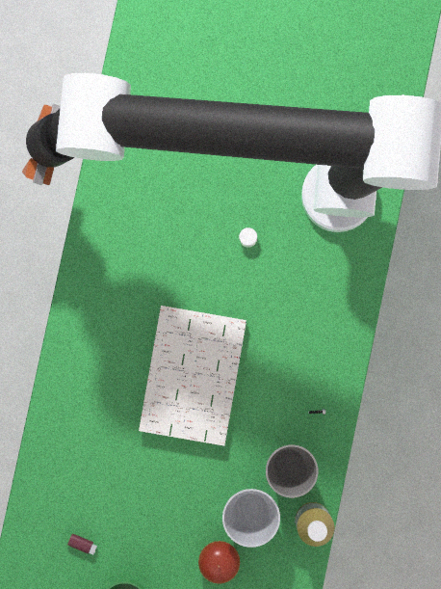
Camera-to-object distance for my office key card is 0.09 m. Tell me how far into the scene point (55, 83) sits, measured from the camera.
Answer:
2.7 m
